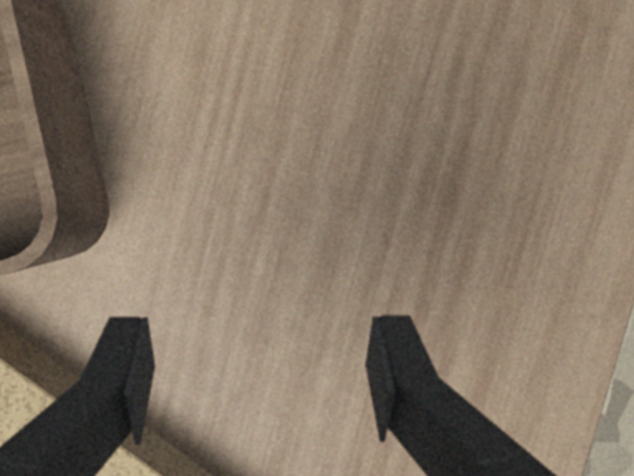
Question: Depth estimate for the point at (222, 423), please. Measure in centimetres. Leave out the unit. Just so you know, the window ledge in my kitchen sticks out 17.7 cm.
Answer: 26.3

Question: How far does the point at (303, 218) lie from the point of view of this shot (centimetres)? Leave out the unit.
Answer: 25.9

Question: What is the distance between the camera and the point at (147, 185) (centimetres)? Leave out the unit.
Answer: 25.4

